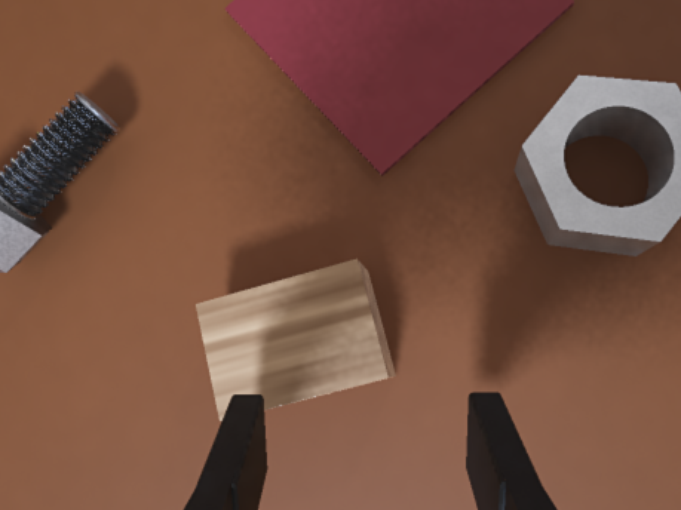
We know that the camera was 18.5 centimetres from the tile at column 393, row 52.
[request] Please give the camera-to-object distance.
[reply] 18.5 centimetres.
